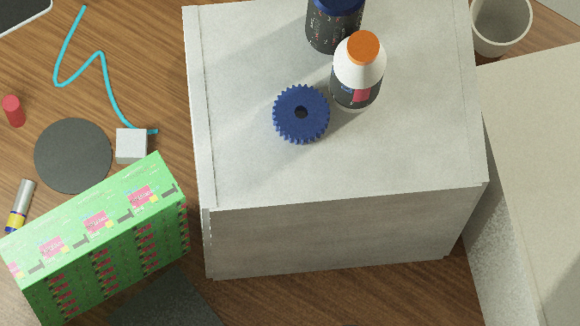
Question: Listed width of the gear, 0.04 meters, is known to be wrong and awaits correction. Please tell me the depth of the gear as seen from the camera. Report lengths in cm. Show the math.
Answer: Real span ≈ 5.5 cm
Opposite edges: (273, 112), (329, 116)
Span in pixels = √((329 − 273)² + (116 − 112)²) = 56 px
Focal length ≈ 2080 px
Distance = focal length × real span / span in pixels = 2080 × 5.5 / 56 = 204.3 cm
